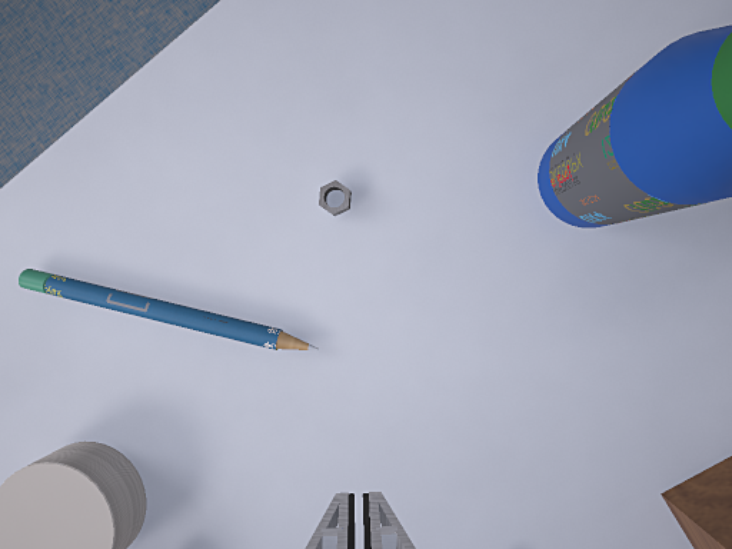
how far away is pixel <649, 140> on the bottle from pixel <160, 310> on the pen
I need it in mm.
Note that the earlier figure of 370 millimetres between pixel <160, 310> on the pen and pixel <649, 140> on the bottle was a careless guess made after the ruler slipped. about 186 millimetres
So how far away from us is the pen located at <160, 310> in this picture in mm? about 192 millimetres
